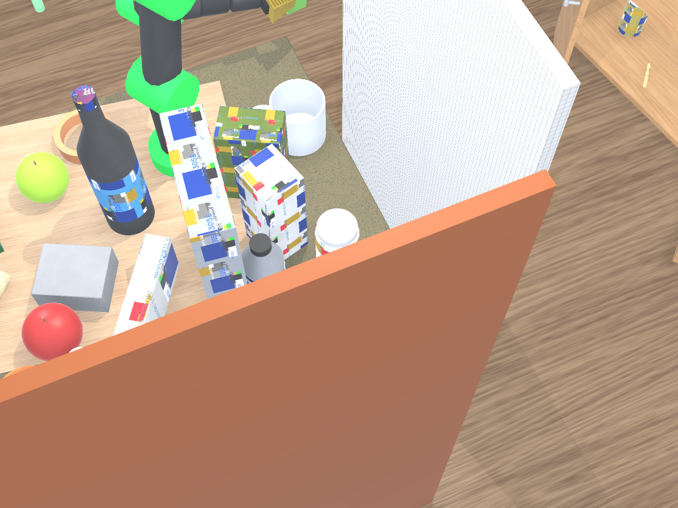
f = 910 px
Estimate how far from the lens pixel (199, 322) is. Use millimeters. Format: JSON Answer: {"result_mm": 774}
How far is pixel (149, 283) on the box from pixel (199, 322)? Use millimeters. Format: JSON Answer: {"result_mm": 511}
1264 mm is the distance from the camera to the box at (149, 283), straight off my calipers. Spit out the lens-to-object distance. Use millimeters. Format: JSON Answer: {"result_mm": 1264}
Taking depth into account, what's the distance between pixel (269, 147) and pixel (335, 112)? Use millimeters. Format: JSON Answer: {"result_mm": 1215}
